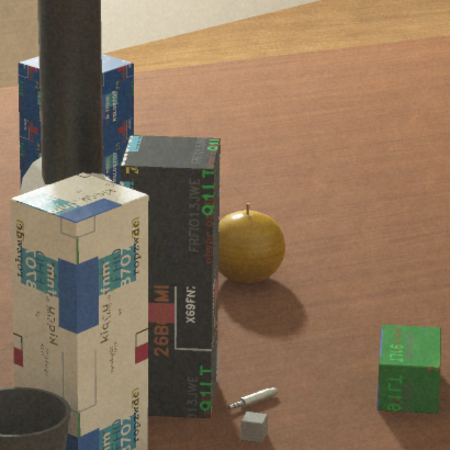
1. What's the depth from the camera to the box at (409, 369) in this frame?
Roughly 1.8 m.
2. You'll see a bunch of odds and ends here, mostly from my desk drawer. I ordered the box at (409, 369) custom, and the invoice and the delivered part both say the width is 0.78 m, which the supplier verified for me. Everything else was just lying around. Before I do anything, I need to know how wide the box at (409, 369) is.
It looks closer to 0.05 m, so I'd double-check that 0.78 m.
